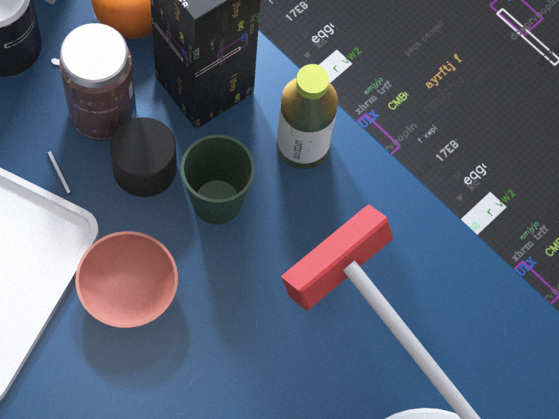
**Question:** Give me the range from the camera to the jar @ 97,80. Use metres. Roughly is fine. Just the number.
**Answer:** 1.3

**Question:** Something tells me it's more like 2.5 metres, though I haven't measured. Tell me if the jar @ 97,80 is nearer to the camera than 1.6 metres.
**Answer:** yes

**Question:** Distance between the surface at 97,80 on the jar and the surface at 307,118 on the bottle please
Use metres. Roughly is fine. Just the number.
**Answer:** 0.2

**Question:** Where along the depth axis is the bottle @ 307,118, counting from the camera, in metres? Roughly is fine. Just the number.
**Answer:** 1.4

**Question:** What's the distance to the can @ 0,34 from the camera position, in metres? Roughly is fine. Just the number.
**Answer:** 1.4

